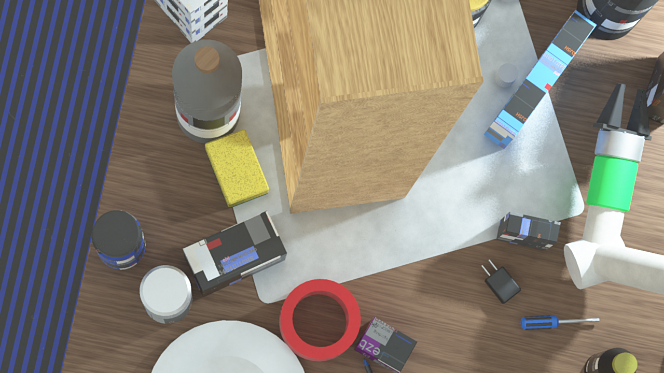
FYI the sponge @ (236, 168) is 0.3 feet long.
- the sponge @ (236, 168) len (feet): 0.3
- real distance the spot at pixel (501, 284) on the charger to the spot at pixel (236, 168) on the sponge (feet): 1.3
